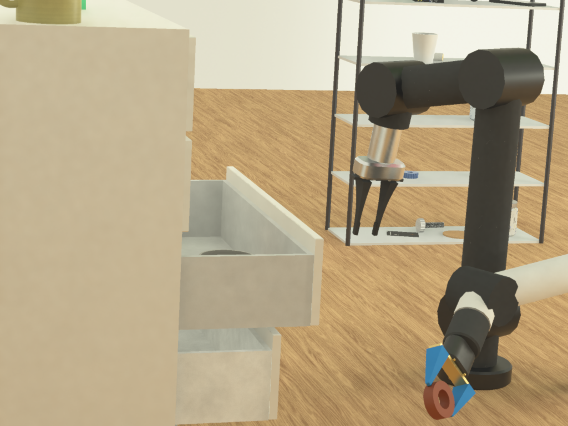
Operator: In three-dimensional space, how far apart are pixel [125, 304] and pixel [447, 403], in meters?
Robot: 0.66 m
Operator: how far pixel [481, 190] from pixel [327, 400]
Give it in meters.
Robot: 0.47 m
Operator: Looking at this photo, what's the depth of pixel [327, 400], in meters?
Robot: 2.56 m
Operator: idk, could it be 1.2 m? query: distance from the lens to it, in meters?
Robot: 2.56 m
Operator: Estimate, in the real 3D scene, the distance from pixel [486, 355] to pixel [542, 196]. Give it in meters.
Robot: 1.96 m
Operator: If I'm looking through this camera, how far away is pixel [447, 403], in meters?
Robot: 2.34 m
